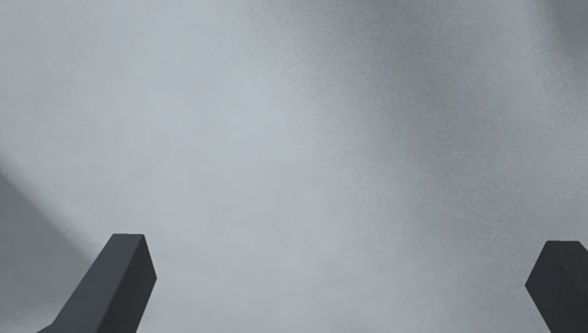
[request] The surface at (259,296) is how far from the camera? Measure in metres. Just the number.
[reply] 0.238
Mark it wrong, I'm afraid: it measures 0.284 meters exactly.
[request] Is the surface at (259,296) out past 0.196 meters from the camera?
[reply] yes
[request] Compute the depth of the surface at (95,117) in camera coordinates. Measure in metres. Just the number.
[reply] 0.197
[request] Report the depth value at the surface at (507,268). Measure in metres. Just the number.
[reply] 0.275
